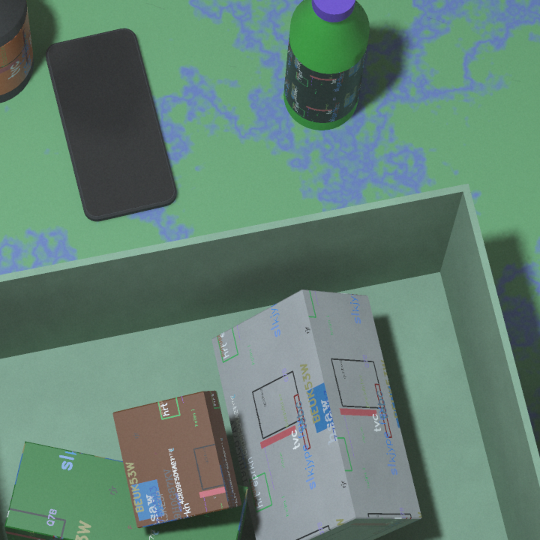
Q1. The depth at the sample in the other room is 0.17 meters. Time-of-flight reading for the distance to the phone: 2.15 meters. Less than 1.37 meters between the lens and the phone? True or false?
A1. False

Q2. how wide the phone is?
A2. 0.08 meters

